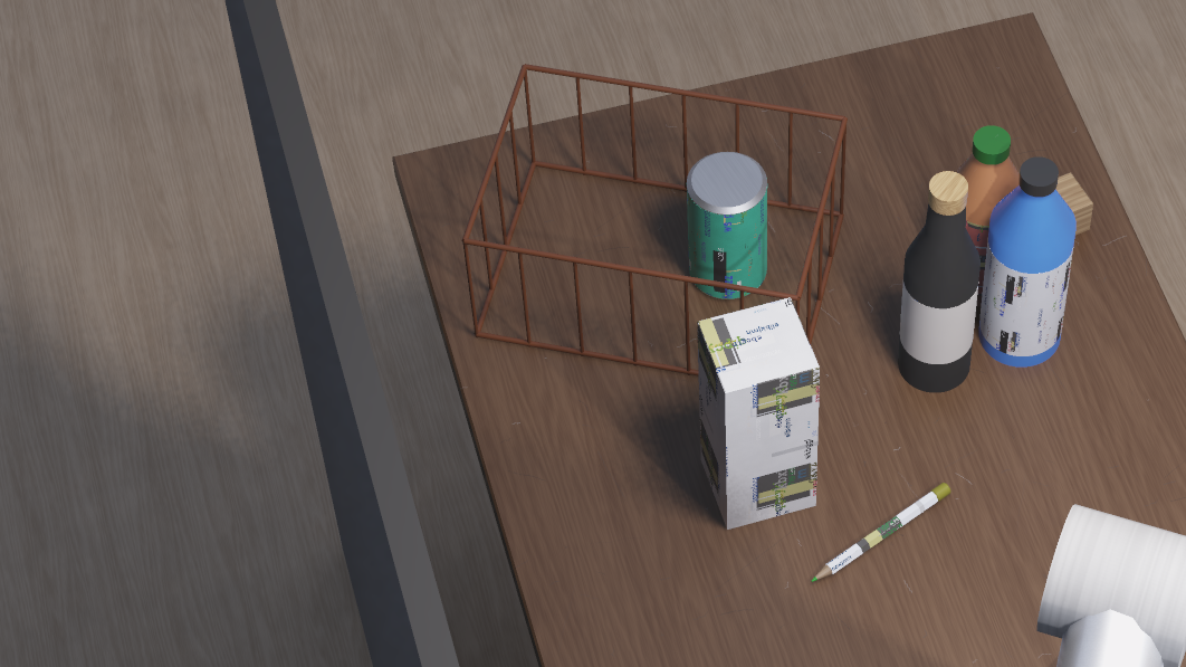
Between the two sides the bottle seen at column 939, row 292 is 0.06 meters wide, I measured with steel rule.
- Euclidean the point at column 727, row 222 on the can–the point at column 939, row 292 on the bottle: 0.2 meters
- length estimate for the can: 0.11 meters
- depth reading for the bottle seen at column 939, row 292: 2.44 meters
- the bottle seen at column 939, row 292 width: 0.06 meters
